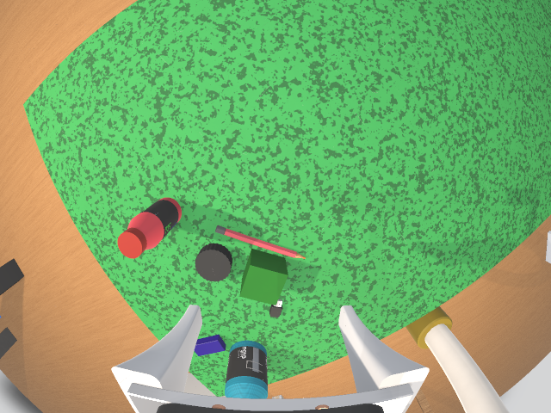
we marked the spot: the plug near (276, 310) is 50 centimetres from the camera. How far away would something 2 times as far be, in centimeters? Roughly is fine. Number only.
100
